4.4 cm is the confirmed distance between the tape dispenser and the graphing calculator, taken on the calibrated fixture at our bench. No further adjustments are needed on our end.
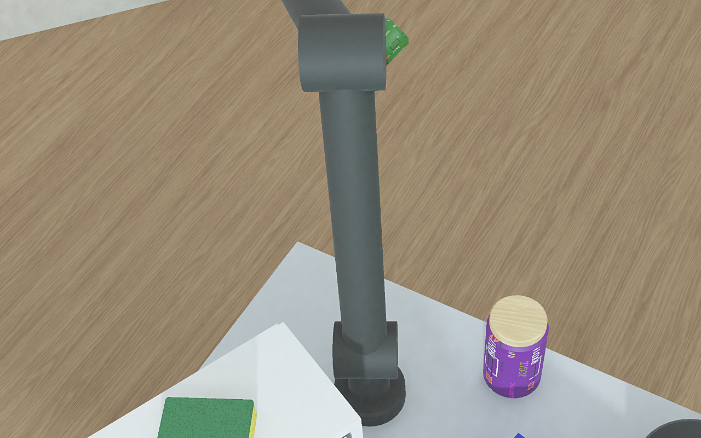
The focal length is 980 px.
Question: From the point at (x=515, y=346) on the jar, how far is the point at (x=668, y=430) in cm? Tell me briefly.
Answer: The point at (x=515, y=346) on the jar and the point at (x=668, y=430) are 23 cm apart.

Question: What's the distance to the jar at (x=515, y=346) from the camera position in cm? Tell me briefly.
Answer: The distance between the lens and the jar at (x=515, y=346) is 132.9 cm.

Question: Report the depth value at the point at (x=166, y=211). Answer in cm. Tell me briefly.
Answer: The range from the camera to the point at (x=166, y=211) is 283.3 cm.

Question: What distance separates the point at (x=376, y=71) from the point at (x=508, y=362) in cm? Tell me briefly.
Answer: The distance from the point at (x=376, y=71) to the point at (x=508, y=362) is 54.1 cm.

